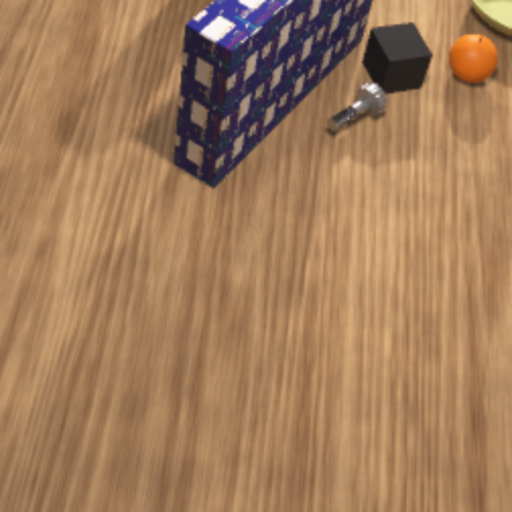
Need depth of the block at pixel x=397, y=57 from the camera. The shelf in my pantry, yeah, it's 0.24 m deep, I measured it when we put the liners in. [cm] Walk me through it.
True size ≈ 8.7 cm
Edge pixels: (362, 62), (431, 53)
Size in the image = √((431 - 362)² + (62 - 53)²) = 70 px
Focal length ≈ 1050 px
Distance = focal length × true size / size in the image = 1050 × 8.7 / 70 = 130.5 cm
